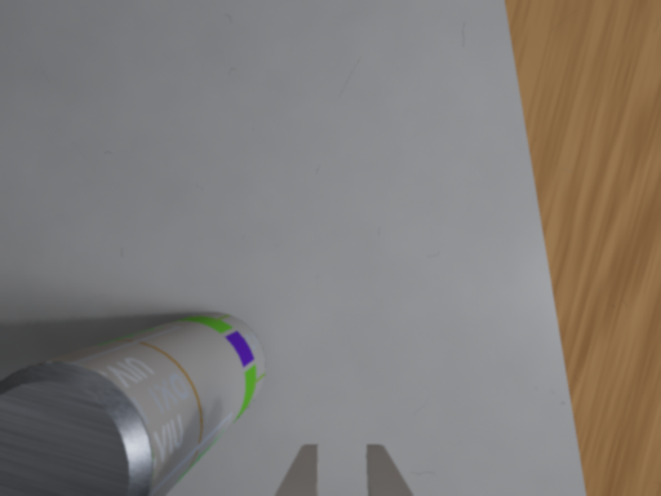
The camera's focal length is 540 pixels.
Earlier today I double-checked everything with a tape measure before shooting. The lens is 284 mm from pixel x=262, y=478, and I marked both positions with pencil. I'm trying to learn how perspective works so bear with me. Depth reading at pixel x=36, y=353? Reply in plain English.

The depth of pixel x=36, y=353 is 299 mm.

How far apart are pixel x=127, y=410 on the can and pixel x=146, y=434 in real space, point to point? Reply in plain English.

Measured point to point, pixel x=127, y=410 on the can and pixel x=146, y=434 are 9 mm apart.

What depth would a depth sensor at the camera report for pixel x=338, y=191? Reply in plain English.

Seen from the camera, pixel x=338, y=191 lies at a depth of 281 mm.

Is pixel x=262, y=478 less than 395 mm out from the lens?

yep

